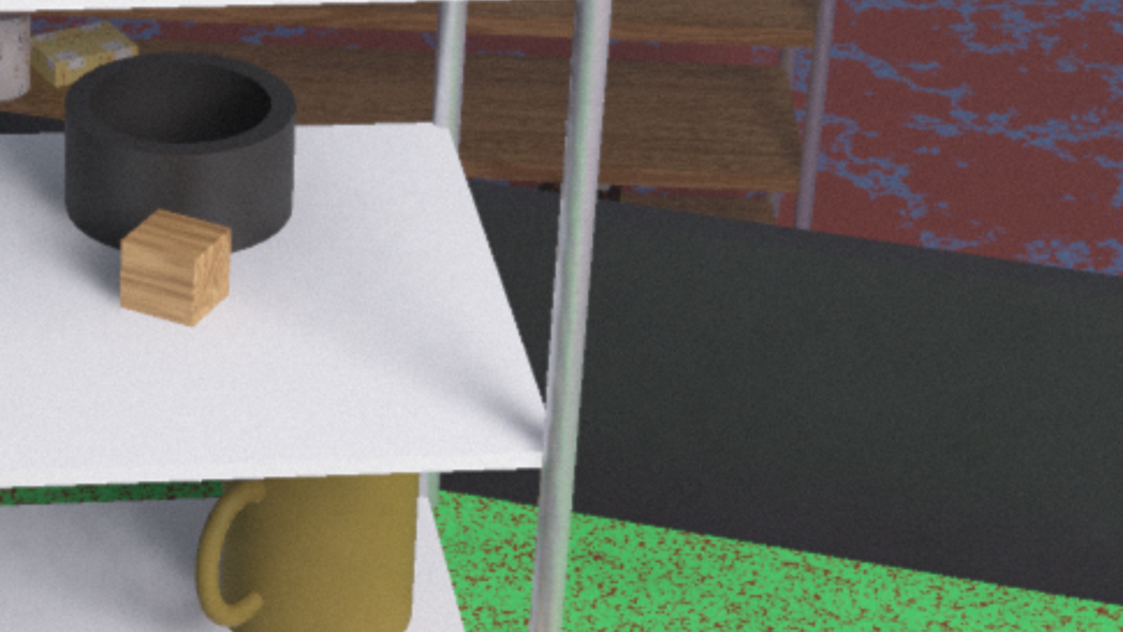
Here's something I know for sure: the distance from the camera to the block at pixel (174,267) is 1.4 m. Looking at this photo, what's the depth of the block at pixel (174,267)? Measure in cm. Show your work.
Depth = 140.0 cm (from the question)
No estimate is needed, so the answer is 140.0 cm.
